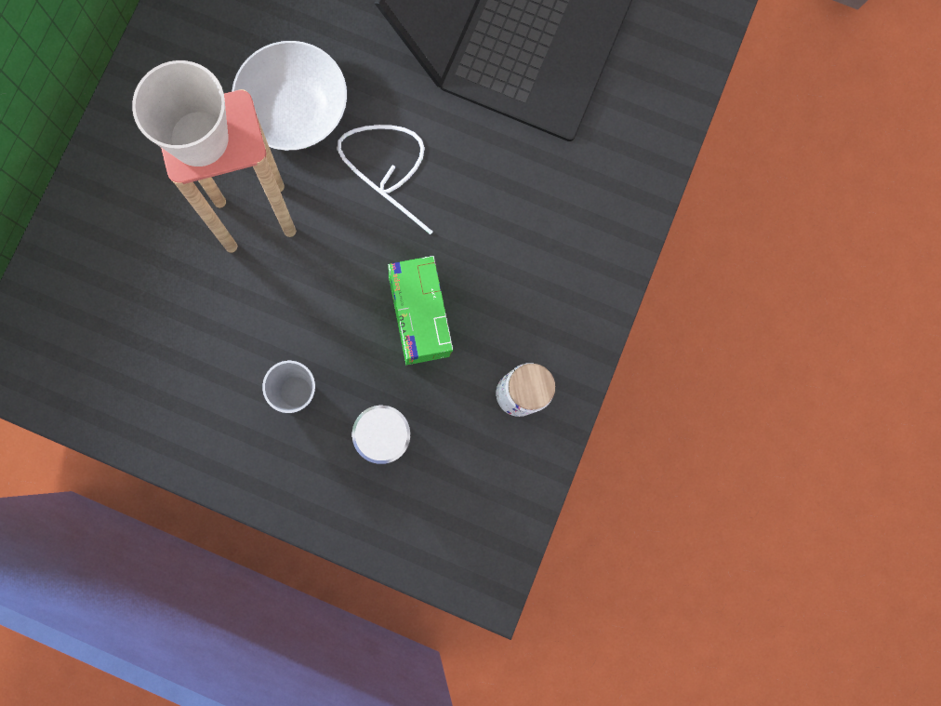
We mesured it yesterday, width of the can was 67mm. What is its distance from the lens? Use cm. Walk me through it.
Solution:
True size = 6.7 cm (given)
Edges: (352, 434), (409, 434)
Size in the image = 409 - 352 = 57 px
Focal length ≈ 870 px
Distance = focal length * true size / size in the image = 870 * 6.7 / 57 = 102.3 cm
